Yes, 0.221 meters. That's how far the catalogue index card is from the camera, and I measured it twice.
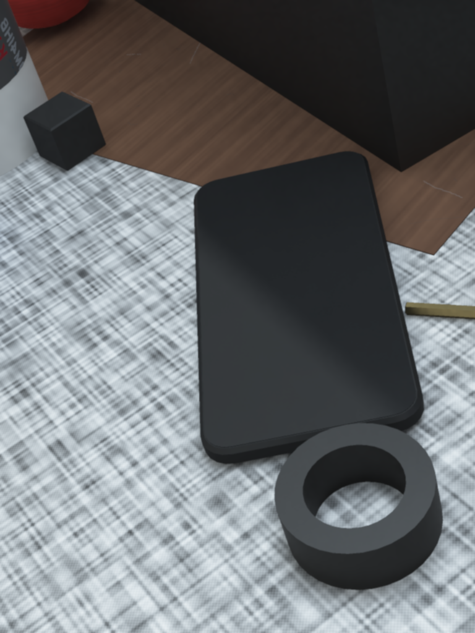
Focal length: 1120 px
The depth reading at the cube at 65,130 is 0.536 meters.
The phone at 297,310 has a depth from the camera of 0.423 meters.
